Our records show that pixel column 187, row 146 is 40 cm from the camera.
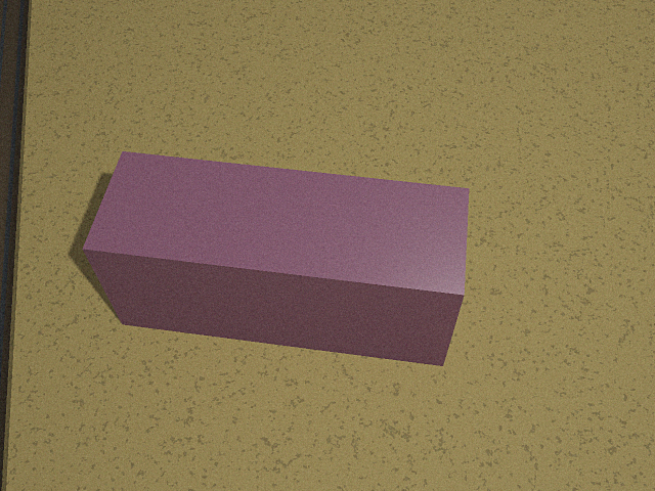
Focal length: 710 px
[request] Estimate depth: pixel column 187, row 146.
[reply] 40 cm
